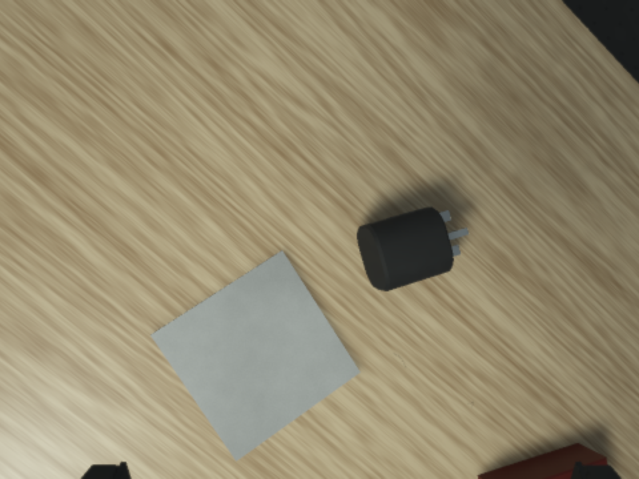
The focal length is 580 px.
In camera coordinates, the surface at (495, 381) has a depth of 37.3 cm.
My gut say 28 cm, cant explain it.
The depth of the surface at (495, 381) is 37.3 cm.
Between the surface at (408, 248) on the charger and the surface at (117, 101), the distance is 18.4 cm.
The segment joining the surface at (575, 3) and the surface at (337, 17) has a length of 99.1 cm.
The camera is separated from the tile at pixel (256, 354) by 34.2 cm.
